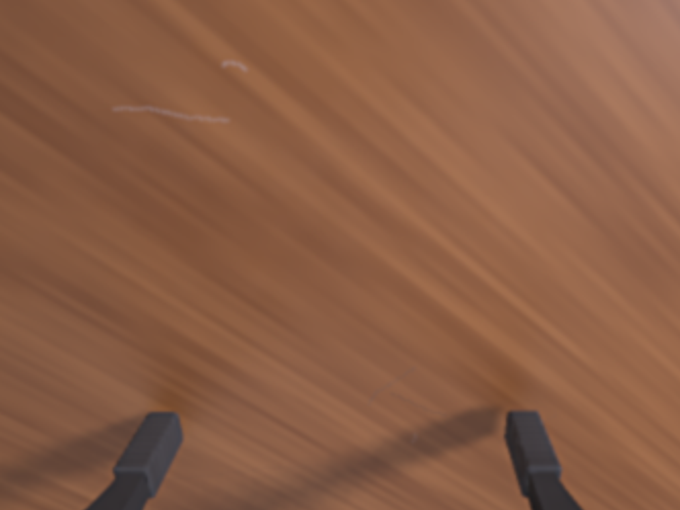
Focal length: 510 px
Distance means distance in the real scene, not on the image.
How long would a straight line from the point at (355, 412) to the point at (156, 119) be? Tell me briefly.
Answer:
Around 7.6 centimeters.
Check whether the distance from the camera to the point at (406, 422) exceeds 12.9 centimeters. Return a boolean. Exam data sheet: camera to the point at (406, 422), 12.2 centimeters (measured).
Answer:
false
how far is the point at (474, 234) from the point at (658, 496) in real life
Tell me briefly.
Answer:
9.7 centimeters
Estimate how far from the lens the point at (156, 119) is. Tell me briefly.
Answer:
9.4 centimeters.
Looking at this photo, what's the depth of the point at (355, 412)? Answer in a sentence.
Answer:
That's 12.1 centimeters.
